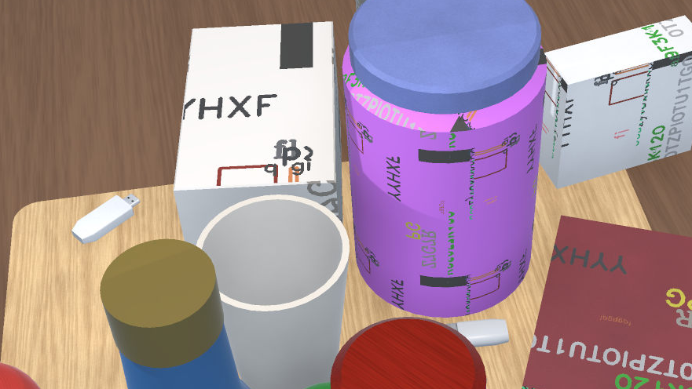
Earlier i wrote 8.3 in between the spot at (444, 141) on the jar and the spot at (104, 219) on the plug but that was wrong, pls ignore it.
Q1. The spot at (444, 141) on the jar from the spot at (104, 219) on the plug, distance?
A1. 8.8 in

